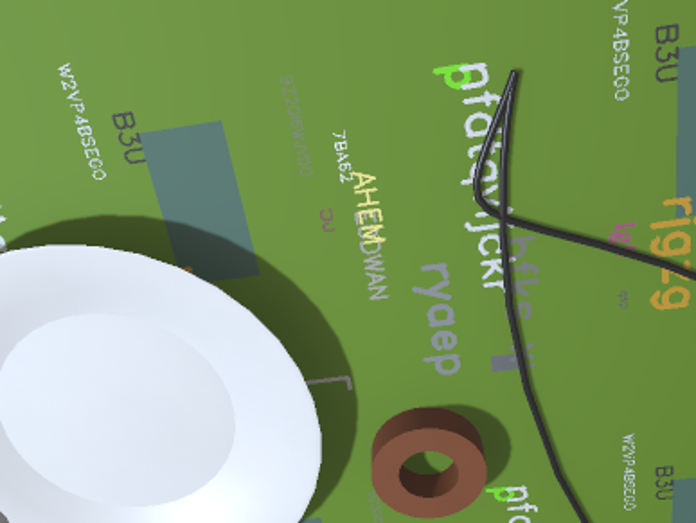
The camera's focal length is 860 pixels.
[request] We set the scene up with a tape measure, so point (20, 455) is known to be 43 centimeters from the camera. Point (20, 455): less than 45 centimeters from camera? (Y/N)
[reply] Y.
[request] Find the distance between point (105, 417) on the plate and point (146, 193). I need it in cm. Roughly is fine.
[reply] 12 centimeters.
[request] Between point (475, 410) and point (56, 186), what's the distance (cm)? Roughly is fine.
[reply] 22 centimeters.
